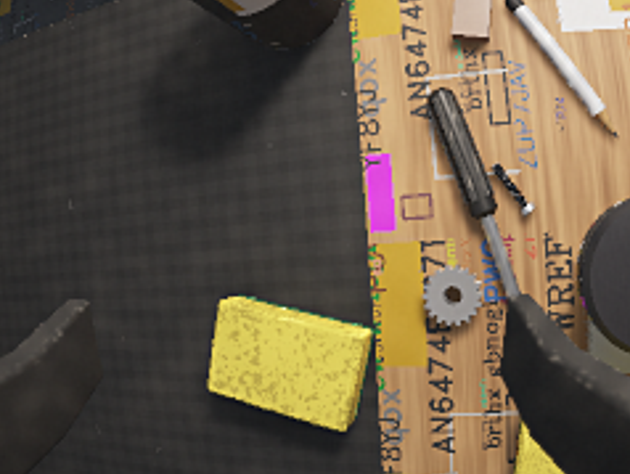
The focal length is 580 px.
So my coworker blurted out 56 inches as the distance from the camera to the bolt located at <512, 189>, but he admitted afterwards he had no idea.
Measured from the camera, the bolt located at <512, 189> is 12 inches away.
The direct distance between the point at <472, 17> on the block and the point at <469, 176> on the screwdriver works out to 4 inches.
